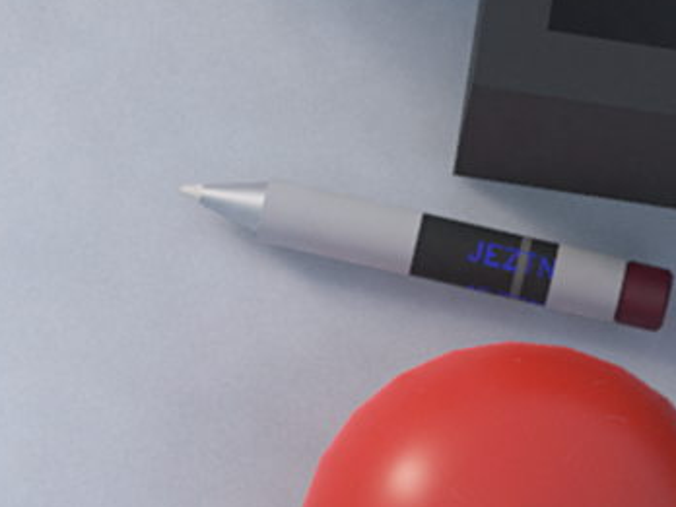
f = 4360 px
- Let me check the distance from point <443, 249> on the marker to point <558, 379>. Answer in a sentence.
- A straight line from point <443, 249> on the marker to point <558, 379> would be 6.5 centimeters long.
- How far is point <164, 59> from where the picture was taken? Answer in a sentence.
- Measured from the camera, point <164, 59> is 85.3 centimeters away.
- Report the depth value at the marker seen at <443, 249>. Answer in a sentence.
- The marker seen at <443, 249> has a depth from the camera of 83.4 centimeters.
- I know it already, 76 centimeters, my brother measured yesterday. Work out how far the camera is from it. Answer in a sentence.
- Seen from the camera, the marker seen at <443, 249> lies at a depth of 76 centimeters.
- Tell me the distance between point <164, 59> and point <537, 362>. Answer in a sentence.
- In the real scene, point <164, 59> and point <537, 362> are separated by 10.5 centimeters, point to point.
